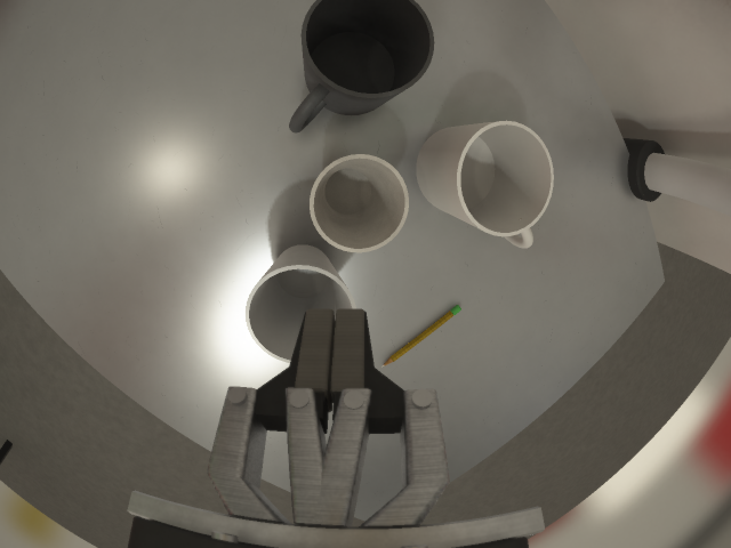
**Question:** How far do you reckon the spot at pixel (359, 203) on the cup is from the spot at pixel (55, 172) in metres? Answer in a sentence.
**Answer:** Going straight from the spot at pixel (359, 203) on the cup to the spot at pixel (55, 172) covers 0.346 metres.

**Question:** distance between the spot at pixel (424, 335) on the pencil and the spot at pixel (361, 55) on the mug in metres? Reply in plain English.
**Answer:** Straight-line distance, the spot at pixel (424, 335) on the pencil to the spot at pixel (361, 55) on the mug: 0.3 metres.

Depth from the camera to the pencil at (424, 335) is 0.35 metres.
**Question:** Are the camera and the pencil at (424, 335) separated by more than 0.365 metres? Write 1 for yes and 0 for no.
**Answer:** 0

